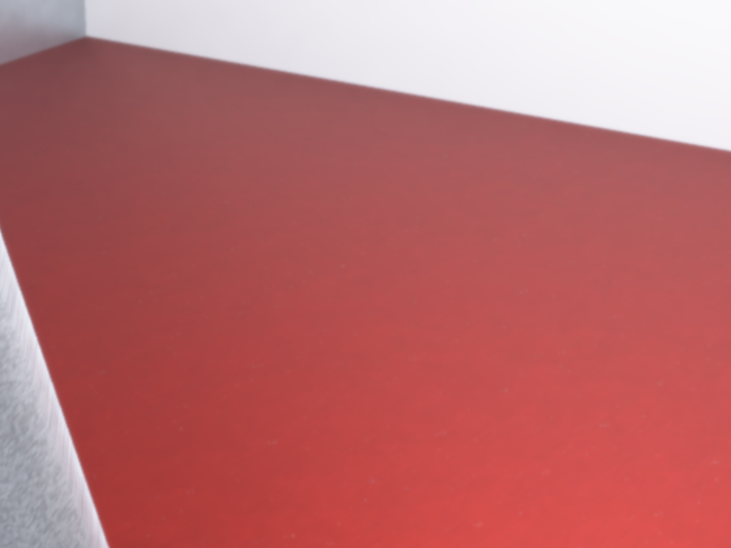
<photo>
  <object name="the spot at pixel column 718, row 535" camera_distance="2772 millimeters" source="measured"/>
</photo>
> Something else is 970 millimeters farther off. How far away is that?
3742 millimeters
